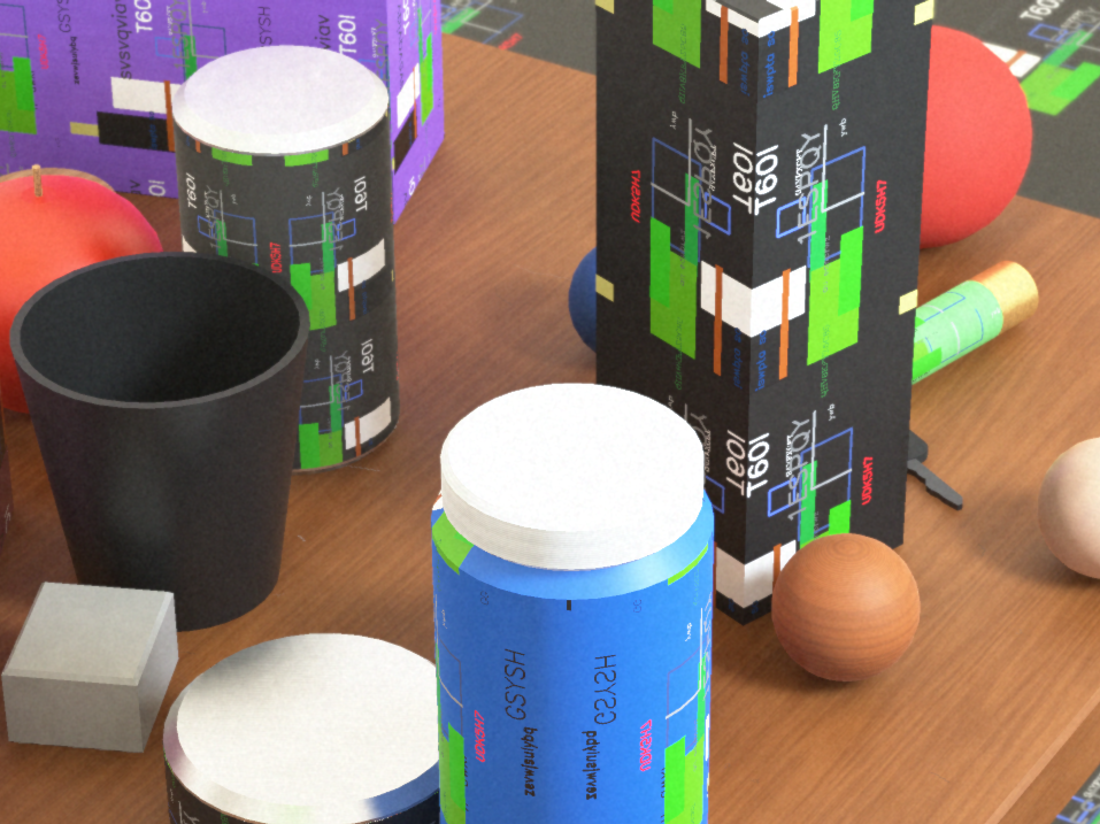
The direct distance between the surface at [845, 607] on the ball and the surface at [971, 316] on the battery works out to 19.3 centimeters.
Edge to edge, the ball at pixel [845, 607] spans 4.2 centimeters.
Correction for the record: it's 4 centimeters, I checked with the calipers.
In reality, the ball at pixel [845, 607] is 4 centimeters wide.
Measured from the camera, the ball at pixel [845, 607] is 100.8 centimeters away.
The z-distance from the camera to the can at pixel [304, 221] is 107.2 centimeters.
